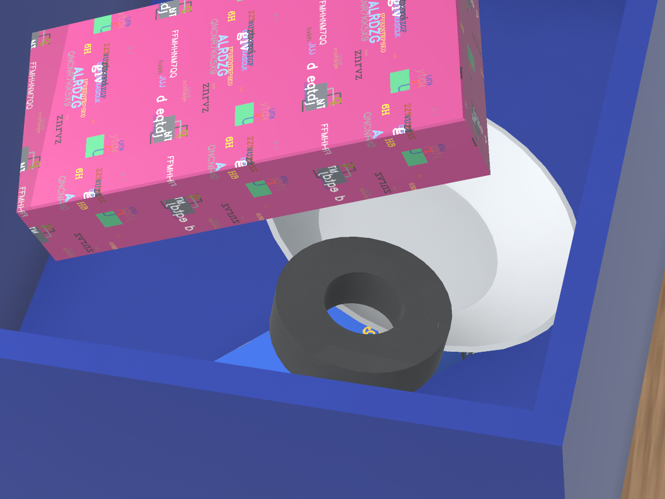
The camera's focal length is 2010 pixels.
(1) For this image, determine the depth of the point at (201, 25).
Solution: around 77.5 cm
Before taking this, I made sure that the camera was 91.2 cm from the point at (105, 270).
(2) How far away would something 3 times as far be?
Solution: 273.6 cm
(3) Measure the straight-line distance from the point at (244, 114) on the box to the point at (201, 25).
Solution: around 4.9 cm
